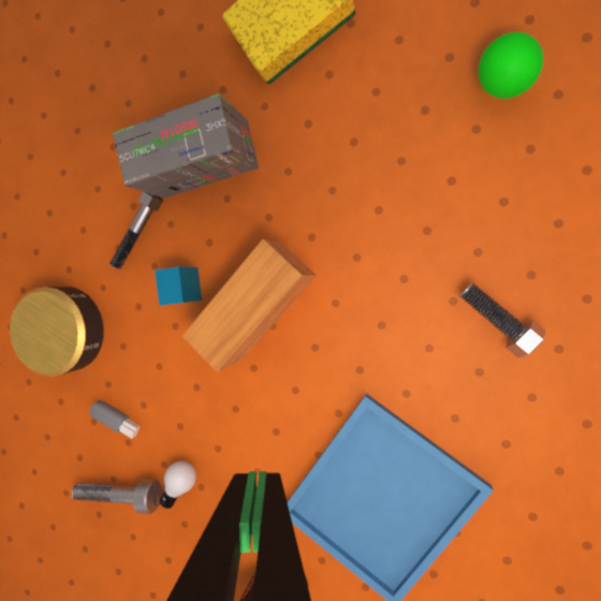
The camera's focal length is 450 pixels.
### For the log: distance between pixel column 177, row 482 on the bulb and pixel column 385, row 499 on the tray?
around 18.4 cm

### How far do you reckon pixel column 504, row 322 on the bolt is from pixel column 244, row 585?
around 33.7 cm

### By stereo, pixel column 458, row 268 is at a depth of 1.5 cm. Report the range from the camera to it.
I think there's been a mix-up: it looks like 36.1 cm, not 1.5 cm.

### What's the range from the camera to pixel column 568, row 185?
around 33.9 cm

